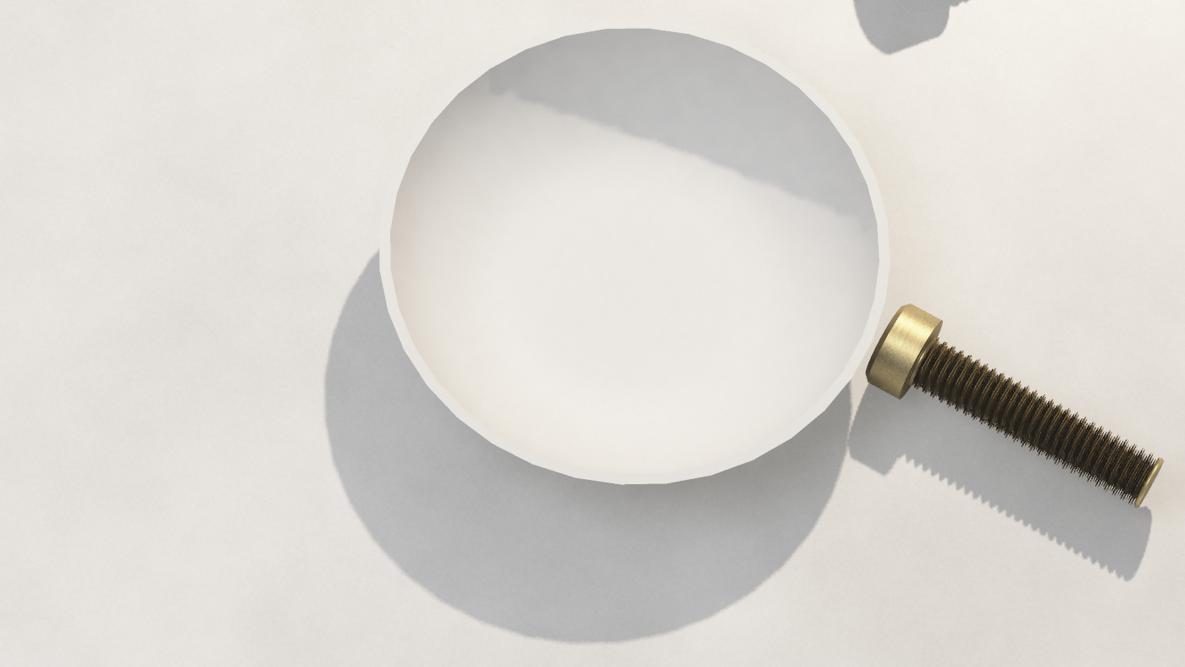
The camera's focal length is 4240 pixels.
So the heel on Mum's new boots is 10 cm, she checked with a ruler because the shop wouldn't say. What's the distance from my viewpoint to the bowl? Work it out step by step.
True span ≈ 13.9 cm
Endpoints: (379, 251), (889, 251)
Span in pixels = 889 - 379 = 510 px
Distance from the camera = focal length · true span / span in pixels = 4240 · 13.9 / 510 = 115.6 cm
